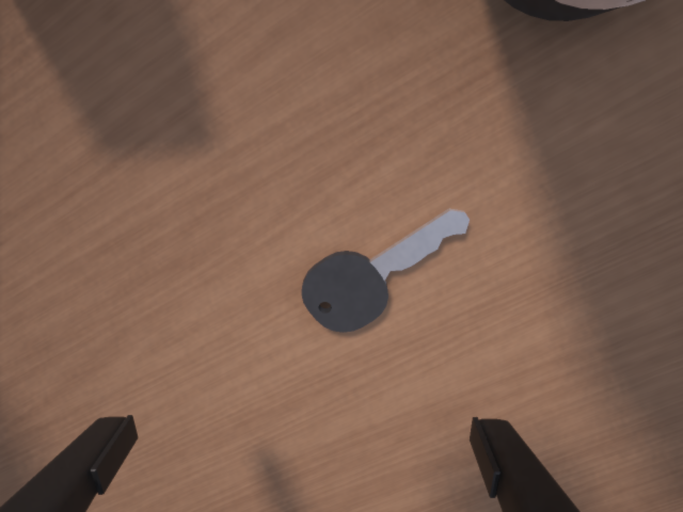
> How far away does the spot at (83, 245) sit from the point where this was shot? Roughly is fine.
12 centimetres
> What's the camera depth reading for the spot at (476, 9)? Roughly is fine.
10 centimetres
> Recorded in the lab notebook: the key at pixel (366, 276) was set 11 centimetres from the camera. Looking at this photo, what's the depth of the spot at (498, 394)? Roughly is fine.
13 centimetres
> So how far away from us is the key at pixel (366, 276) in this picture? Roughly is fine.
11 centimetres
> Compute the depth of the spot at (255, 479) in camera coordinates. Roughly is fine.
14 centimetres
